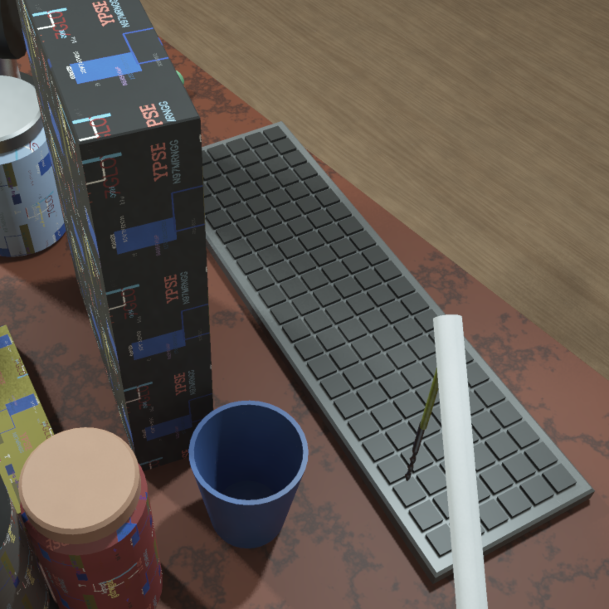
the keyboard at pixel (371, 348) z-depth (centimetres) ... 66.2
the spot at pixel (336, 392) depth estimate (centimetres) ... 63.5
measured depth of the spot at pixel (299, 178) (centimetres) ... 78.1
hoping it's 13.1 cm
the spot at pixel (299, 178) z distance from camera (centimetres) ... 78.1
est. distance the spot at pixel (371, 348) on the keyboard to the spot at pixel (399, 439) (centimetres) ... 7.9
